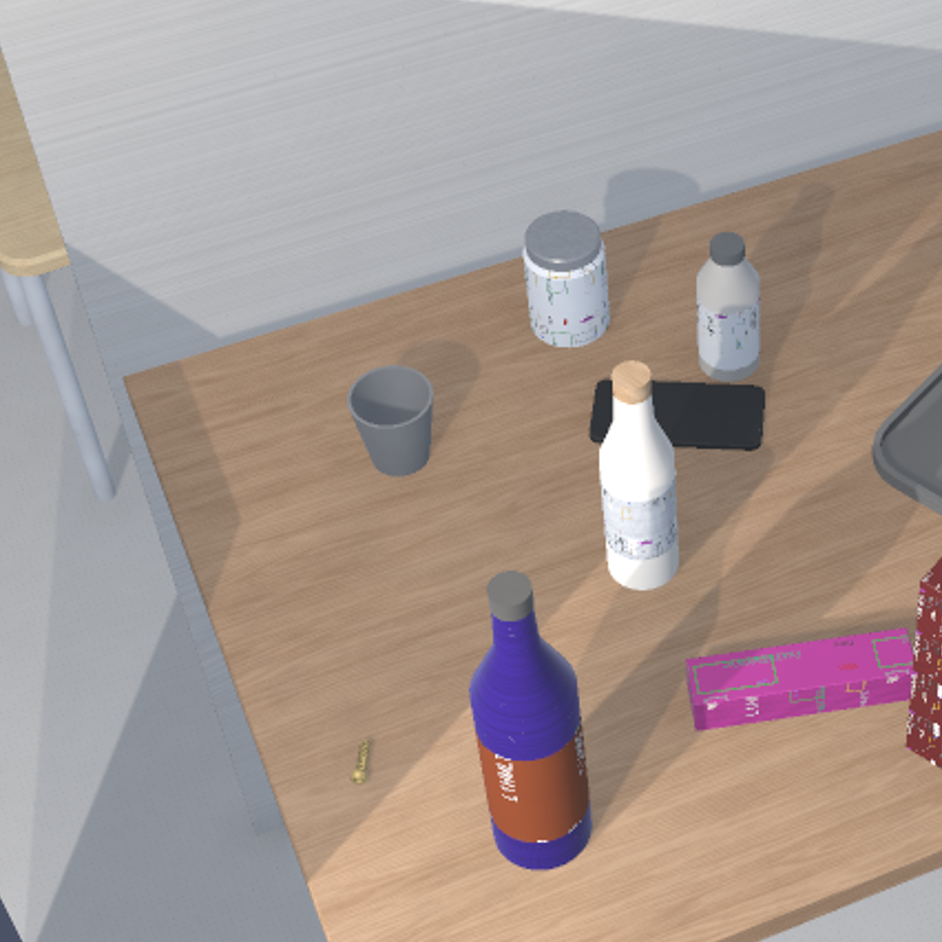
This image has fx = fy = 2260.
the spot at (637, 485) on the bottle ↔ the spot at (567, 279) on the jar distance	0.9 feet.
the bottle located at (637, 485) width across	0.2 feet.
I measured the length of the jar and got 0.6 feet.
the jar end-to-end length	0.6 feet.
